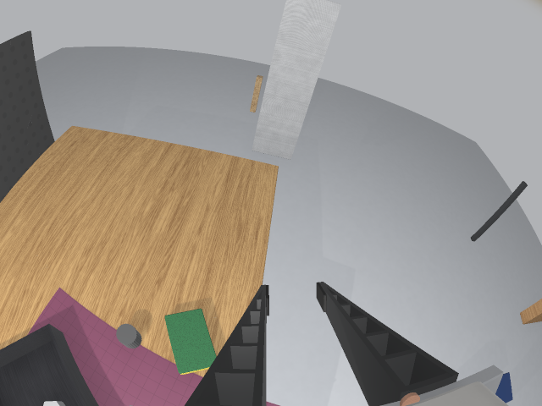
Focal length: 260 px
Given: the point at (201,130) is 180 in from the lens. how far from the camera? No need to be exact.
180 in.

